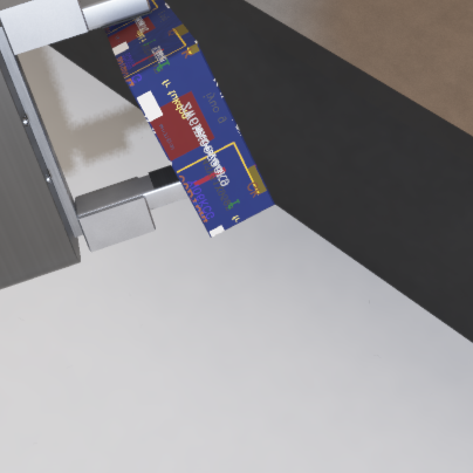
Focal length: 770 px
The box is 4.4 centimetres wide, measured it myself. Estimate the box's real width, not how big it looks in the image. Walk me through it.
True size ≈ 4.4 cm (given)
So the width is 4.4 cm.
